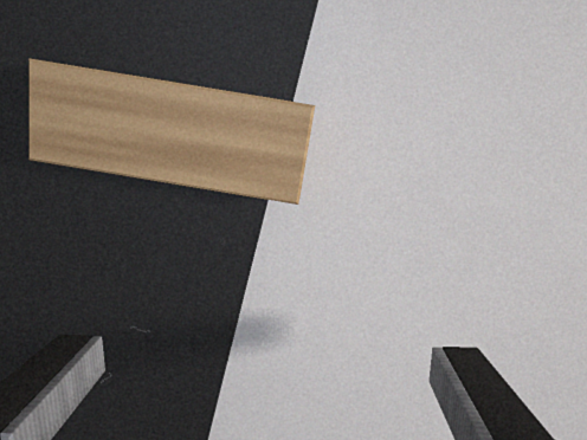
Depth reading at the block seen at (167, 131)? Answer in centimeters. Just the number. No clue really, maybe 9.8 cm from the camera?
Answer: 11.3
